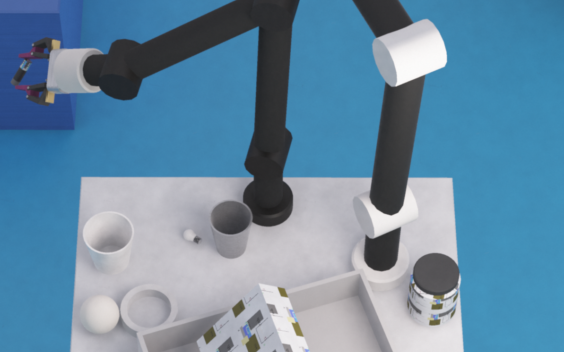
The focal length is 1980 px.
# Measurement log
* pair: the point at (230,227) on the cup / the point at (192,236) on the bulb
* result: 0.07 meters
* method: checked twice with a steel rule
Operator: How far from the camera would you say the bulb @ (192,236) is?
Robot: About 3.48 meters
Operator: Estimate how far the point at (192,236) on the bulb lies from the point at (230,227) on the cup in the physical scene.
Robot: 0.07 meters
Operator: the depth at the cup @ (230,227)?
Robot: About 3.49 meters
